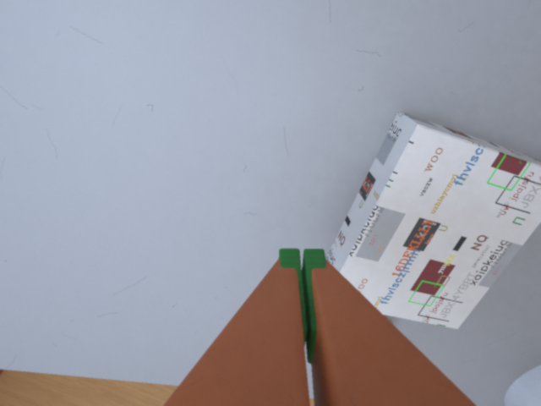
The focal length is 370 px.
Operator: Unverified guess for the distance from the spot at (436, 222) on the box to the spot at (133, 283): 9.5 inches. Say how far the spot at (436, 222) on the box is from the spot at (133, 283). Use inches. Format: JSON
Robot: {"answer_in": 6.9}
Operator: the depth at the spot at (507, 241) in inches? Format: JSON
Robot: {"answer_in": 7.9}
